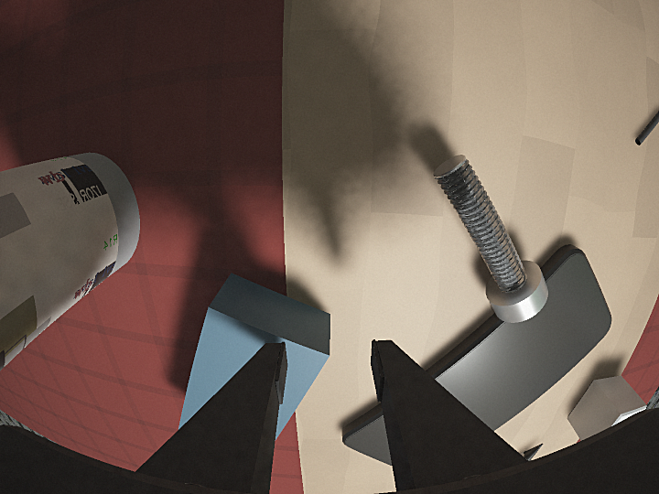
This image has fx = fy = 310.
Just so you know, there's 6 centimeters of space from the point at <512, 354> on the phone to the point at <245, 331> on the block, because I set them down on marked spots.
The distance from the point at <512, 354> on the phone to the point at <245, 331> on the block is 6 centimeters.
